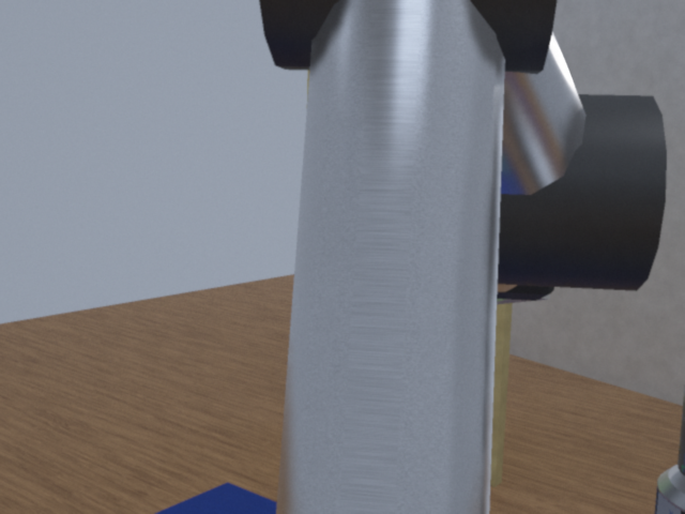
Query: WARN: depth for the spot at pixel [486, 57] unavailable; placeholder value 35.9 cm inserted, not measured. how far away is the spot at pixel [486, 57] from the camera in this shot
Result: 23.1 cm.
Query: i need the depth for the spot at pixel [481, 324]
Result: 22 cm.
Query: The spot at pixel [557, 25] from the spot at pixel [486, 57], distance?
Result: 394 cm.
